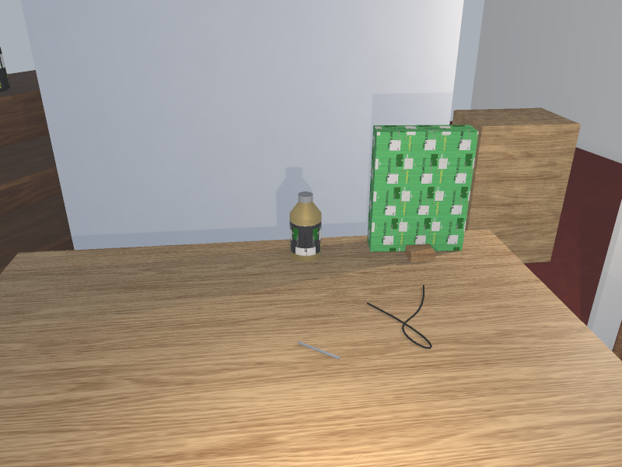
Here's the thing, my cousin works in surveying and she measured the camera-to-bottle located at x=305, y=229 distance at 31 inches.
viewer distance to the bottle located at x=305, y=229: 31 inches.
